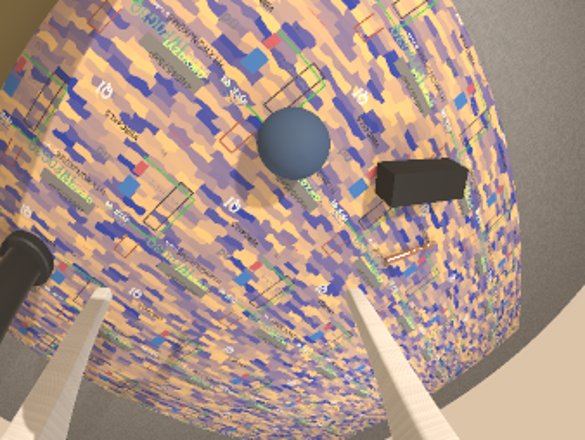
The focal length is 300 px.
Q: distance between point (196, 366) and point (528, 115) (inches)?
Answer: 80.3 inches
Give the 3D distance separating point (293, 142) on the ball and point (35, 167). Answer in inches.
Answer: 11.9 inches
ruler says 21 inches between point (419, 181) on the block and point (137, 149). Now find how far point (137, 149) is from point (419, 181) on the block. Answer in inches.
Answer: 21 inches
